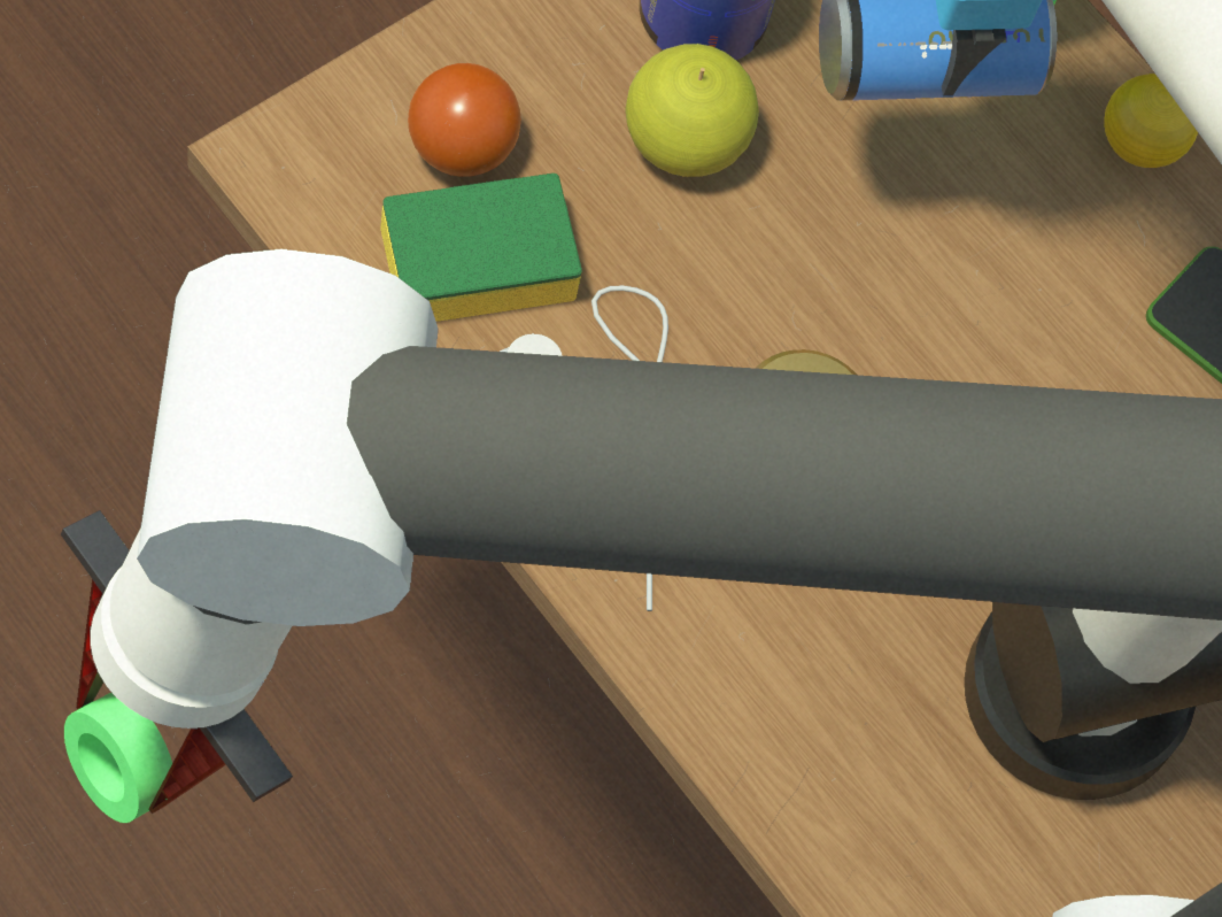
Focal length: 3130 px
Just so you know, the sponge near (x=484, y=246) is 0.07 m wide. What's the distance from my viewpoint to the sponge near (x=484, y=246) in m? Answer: About 1.67 m.
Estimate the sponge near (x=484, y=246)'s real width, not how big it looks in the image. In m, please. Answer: 0.07 m.
